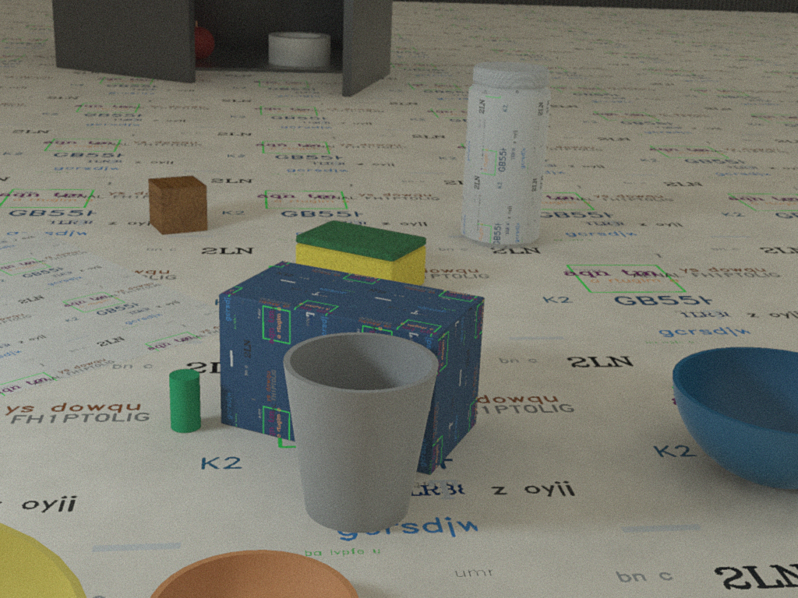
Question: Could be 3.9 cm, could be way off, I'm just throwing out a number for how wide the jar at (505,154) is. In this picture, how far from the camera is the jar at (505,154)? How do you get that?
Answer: Real span ≈ 6.8 cm
Edges: (465, 152), (544, 157)
Span in pixels = sqrt((544 - 465)^2 + (157 - 152)^2) = 79 px
Focal length ≈ 1100 px
Distance from the camera = focal length * real span / span in pixels = 1100 * 6.8 / 79 = 94.7 cm
